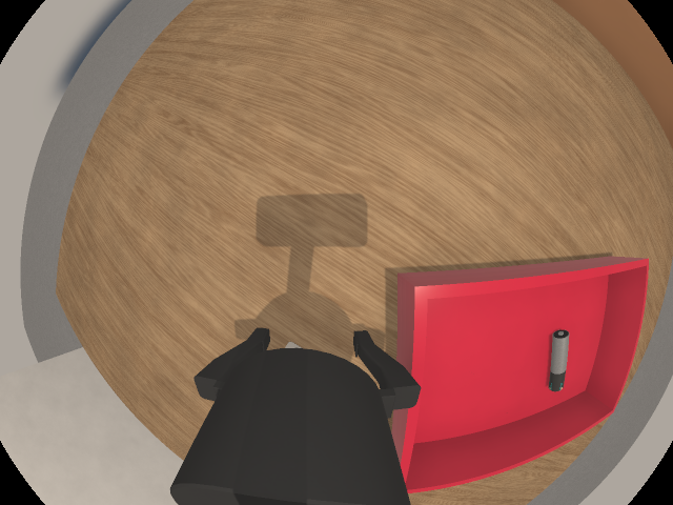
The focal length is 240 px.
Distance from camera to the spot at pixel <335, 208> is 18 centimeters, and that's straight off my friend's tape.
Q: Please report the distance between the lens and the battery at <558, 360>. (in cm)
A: 14.2
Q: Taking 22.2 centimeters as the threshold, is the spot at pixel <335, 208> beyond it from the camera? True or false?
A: False.
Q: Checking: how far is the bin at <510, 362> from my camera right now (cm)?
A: 16.3
